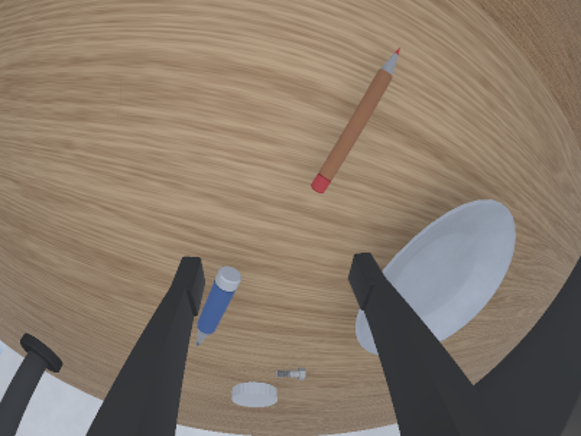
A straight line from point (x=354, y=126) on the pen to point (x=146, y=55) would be 11.7 centimeters long.
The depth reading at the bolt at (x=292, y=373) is 22 centimeters.
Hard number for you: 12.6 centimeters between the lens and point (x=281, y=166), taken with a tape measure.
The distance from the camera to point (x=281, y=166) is 12.6 centimeters.
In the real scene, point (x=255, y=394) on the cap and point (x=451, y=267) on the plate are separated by 23.3 centimeters, point to point.
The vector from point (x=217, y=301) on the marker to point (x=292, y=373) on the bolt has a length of 13.2 centimeters.
